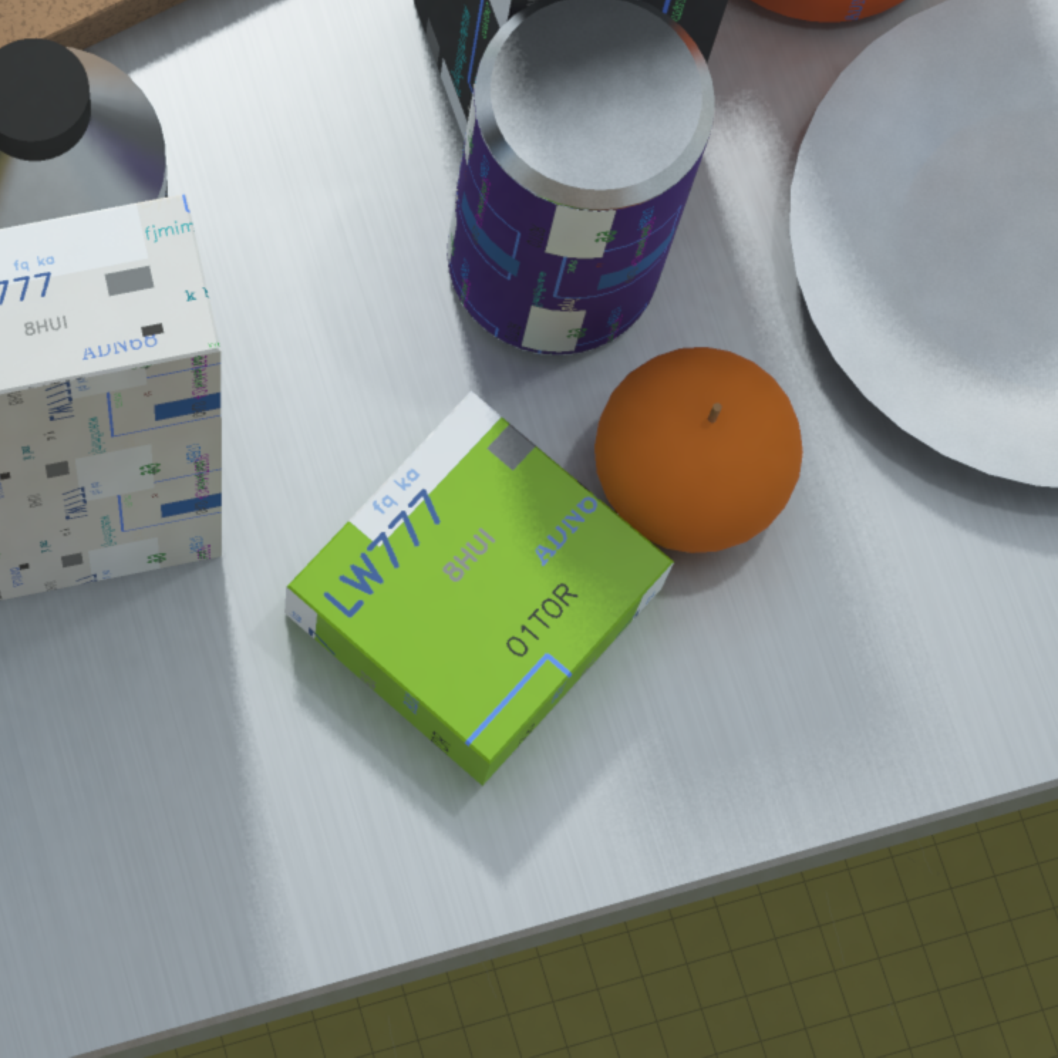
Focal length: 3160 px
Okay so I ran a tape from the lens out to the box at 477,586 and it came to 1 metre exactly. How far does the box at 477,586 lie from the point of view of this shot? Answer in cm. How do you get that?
Depth ~ 100.0 cm (as stated)
There's nothing to calculate: the depth is 100.0 cm.
